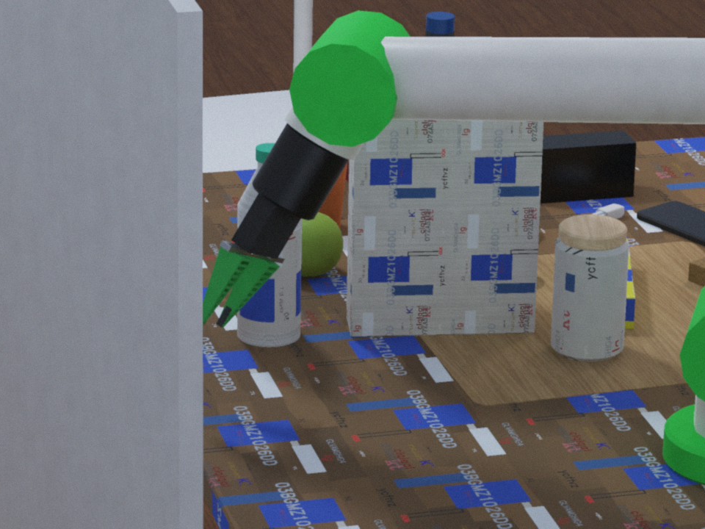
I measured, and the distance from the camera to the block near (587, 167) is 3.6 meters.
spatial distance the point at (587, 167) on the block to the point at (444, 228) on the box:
0.5 meters
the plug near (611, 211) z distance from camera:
3.5 meters
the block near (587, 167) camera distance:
3.6 meters
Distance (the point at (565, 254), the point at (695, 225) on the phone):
0.4 meters
